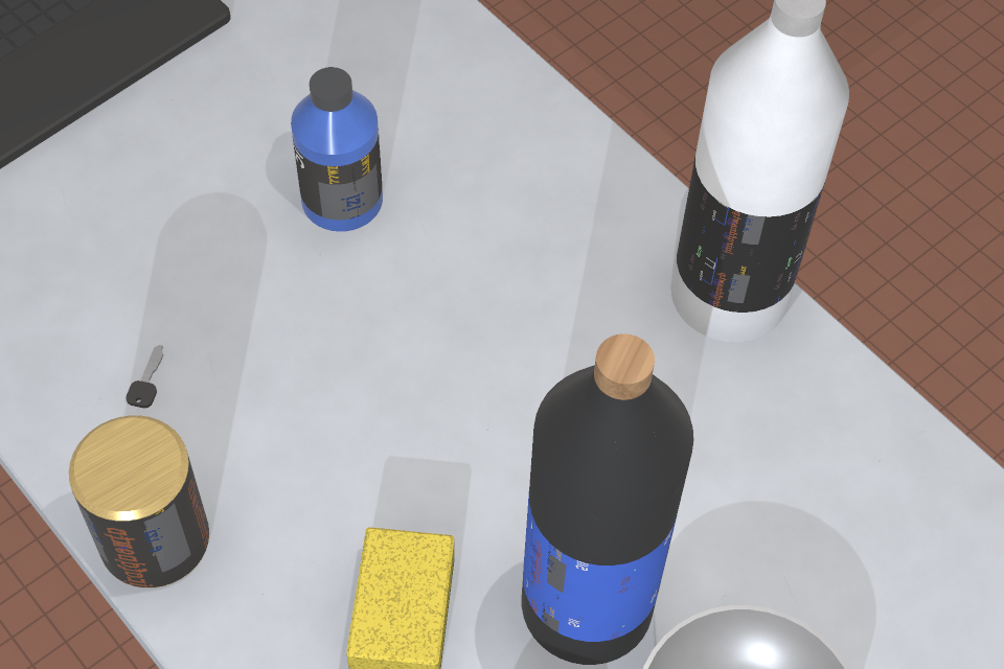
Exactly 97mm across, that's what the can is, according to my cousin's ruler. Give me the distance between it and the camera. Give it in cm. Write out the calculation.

True size ≈ 9.7 cm (as stated)
Edges: (85, 520), (196, 483)
Apparent size = √((196 − 85)² + (520 − 483)²) = 117 px
Focal length ≈ 1680 px
Distance = focal length × true size ÷ apparent size = 1680 × 9.7 ÷ 117 = 139.3 cm
